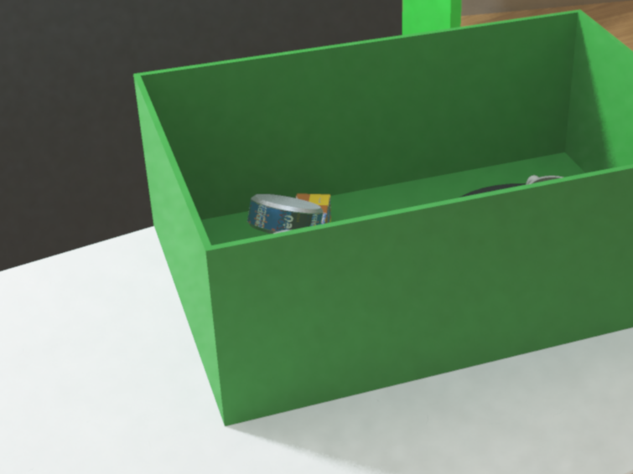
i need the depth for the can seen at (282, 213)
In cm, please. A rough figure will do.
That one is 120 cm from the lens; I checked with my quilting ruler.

120 cm

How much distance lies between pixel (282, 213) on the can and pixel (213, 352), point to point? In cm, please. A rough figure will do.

19 cm

